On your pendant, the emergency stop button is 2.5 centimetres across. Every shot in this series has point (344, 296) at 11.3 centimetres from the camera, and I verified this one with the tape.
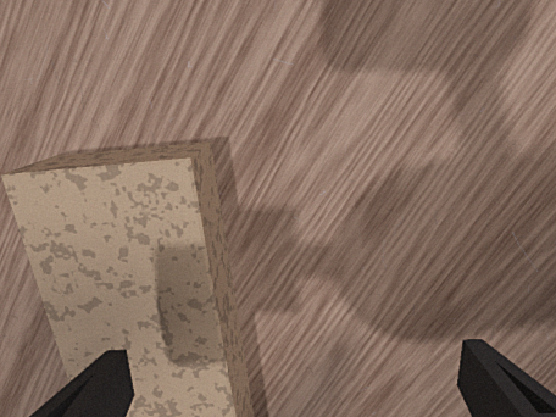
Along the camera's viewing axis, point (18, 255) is 11.4 centimetres out.
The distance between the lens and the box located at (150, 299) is 9.2 centimetres.
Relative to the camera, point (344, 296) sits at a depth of 11.3 centimetres.
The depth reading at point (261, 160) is 10.2 centimetres.
